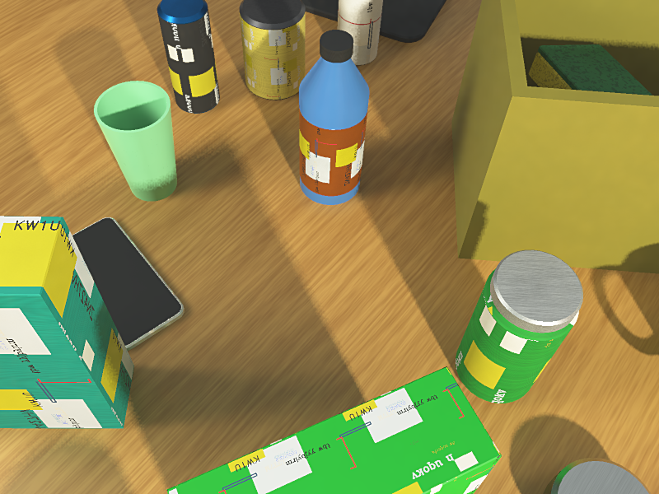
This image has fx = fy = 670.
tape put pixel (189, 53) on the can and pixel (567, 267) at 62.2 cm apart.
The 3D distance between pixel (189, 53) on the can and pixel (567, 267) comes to 62.2 cm.
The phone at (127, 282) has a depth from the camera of 88.9 cm.
